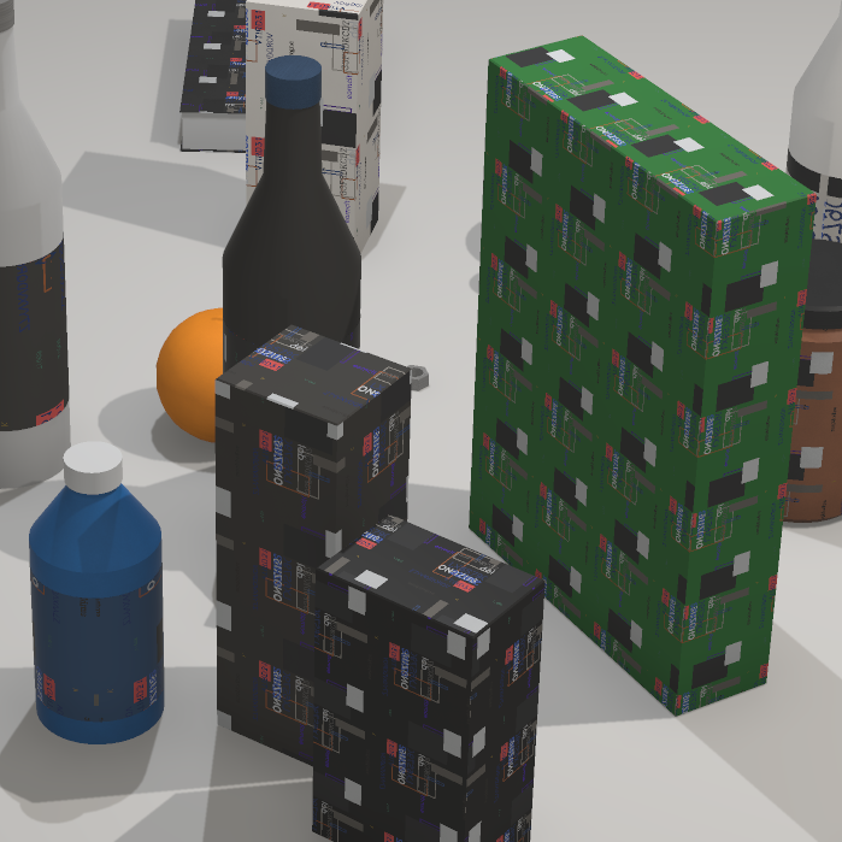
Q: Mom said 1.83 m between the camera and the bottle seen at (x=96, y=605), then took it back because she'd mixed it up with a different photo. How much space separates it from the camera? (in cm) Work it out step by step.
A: Physical size ≈ 6.7 cm
Endpoints: (32, 595), (162, 590)
Apparent size = √((162 - 32)² + (595 - 590)²) = 130 px
Focal length ≈ 3320 px
Distance = focal length · physical size / apparent size = 3320 · 6.7 / 130 = 171.1 cm
